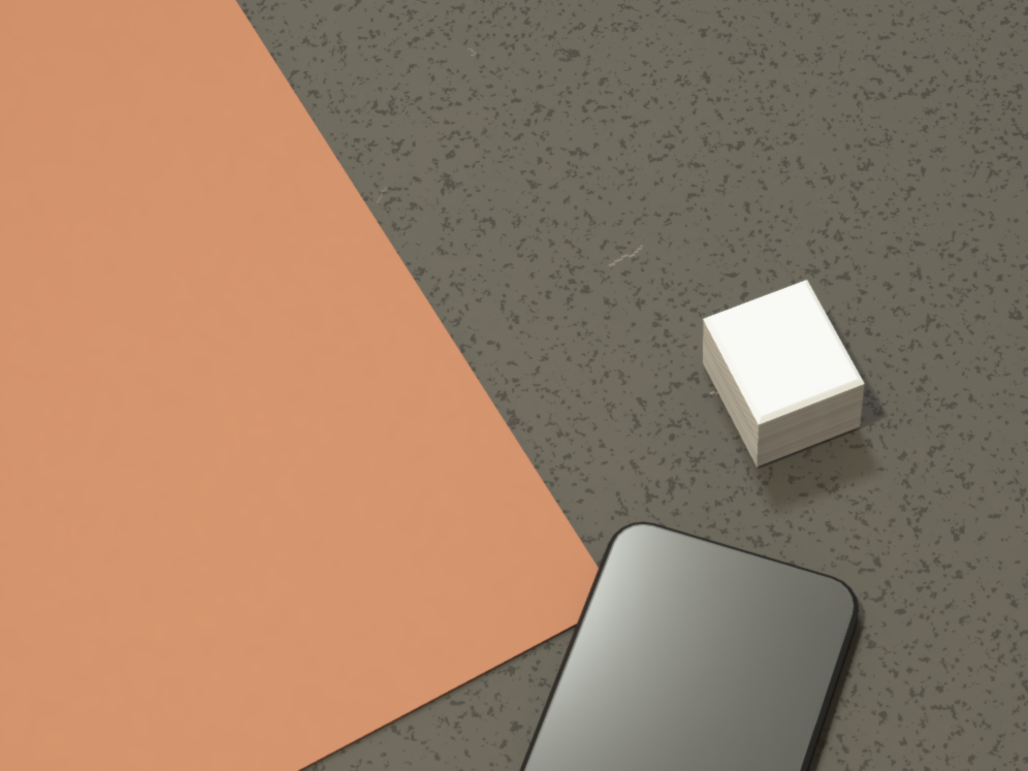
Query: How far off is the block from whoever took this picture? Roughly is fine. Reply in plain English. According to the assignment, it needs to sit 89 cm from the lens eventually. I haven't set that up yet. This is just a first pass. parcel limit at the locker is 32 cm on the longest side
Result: 74 cm or so.
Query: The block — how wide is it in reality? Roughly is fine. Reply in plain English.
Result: 4 cm
